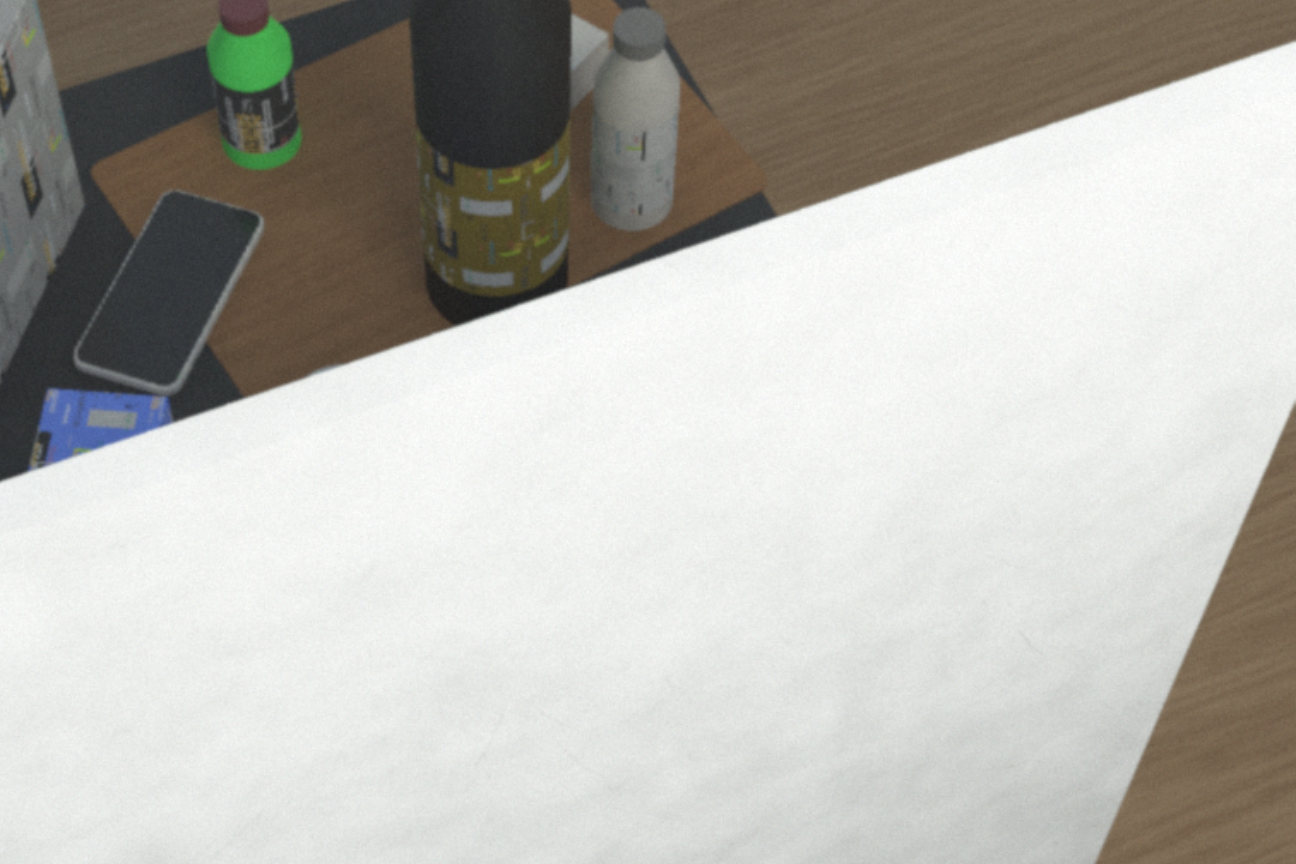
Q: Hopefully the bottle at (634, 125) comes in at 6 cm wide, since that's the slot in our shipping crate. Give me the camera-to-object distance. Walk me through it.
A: Physical span ~ 5.0 cm
Edges: (592, 117), (676, 119)
Apparent span = sqrt((676 - 592)**2 + (119 - 117)**2) = 84 px
Focal length ~ 2550 px
Distance = focal length * physical span / apparent span = 2550 * 5.0 / 84 = 151.8 cm
